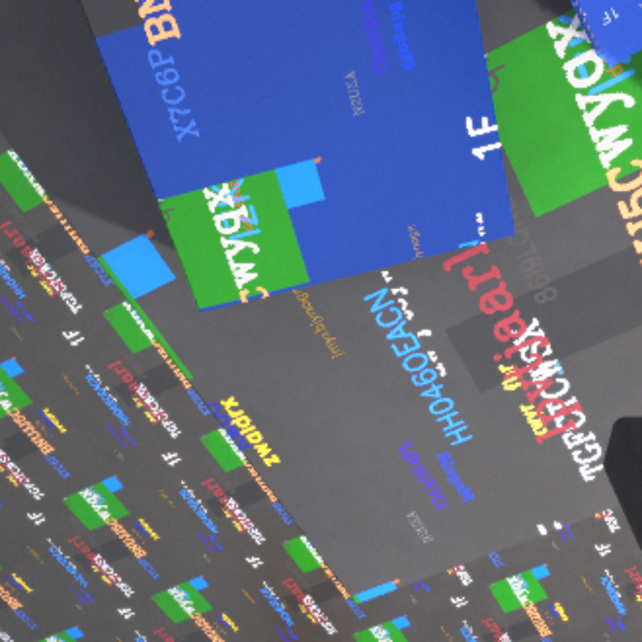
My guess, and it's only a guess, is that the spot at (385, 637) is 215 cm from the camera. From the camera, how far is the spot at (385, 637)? 168 cm.
